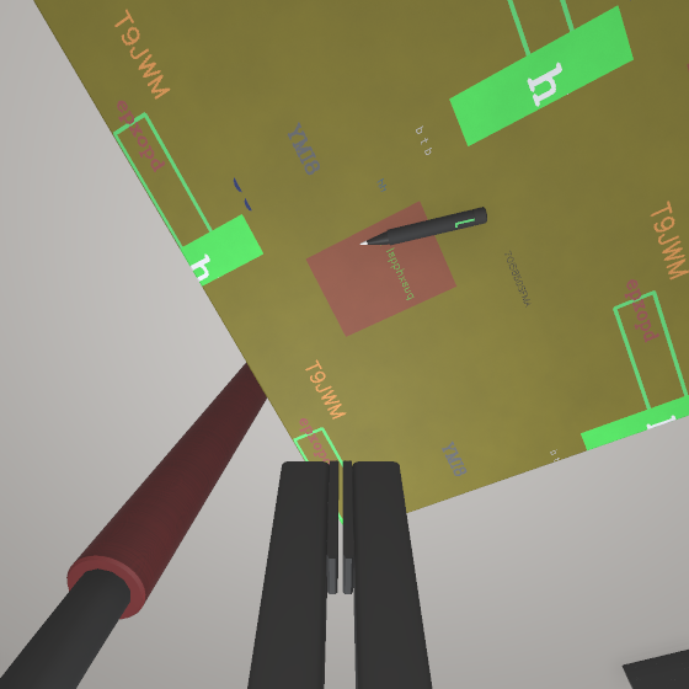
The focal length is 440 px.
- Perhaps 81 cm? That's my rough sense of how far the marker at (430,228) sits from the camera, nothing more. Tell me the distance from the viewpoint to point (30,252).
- approximately 113.7 cm
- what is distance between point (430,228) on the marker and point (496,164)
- approximately 6.8 cm
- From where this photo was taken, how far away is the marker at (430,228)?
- approximately 34 cm
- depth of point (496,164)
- approximately 33.4 cm
